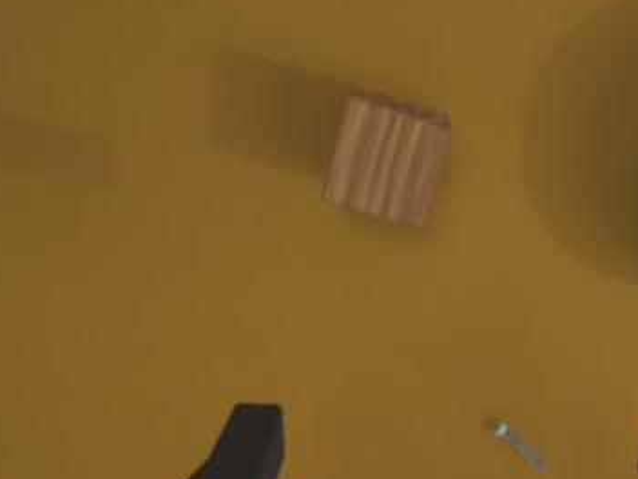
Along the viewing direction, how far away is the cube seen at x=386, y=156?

About 18.8cm.

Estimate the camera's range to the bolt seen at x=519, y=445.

About 23.5cm.

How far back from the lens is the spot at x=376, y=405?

About 24.2cm.

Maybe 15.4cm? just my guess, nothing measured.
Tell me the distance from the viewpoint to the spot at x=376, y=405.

About 24.2cm.

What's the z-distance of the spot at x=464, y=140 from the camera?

About 21.1cm.

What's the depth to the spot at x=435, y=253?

About 22.3cm.

